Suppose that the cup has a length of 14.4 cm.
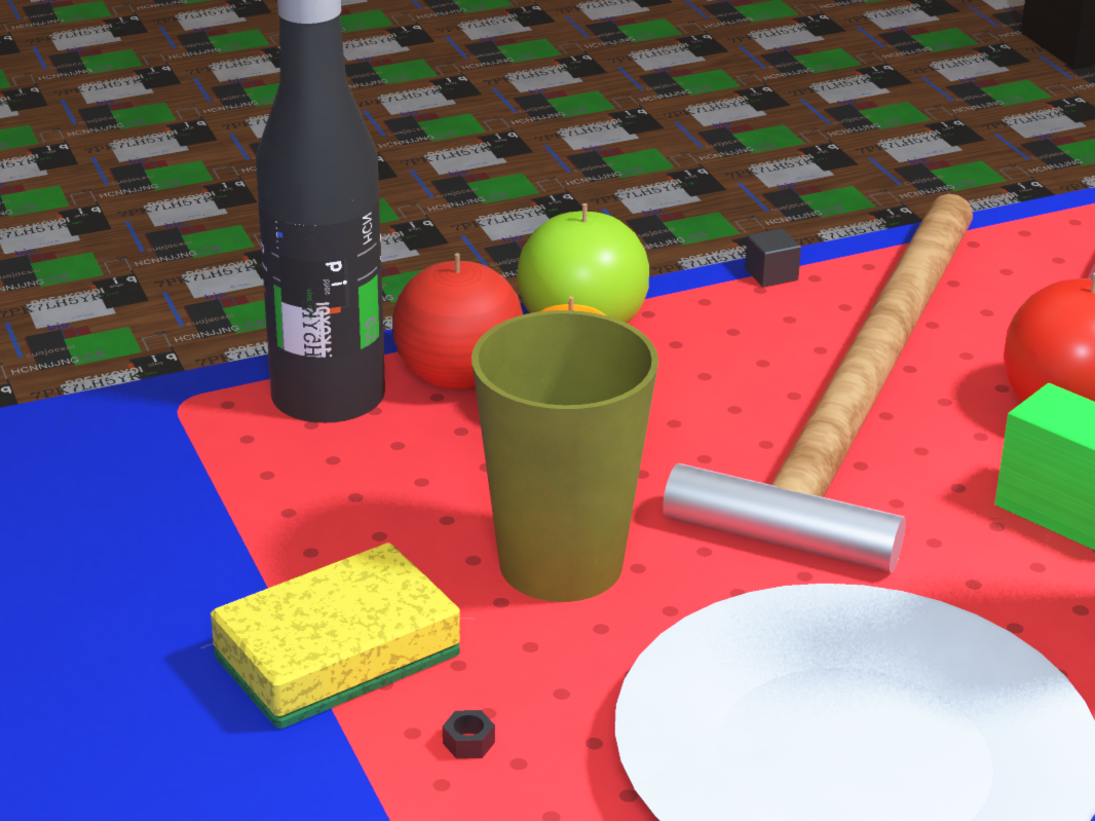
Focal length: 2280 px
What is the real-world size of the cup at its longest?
14.4 cm end to end.
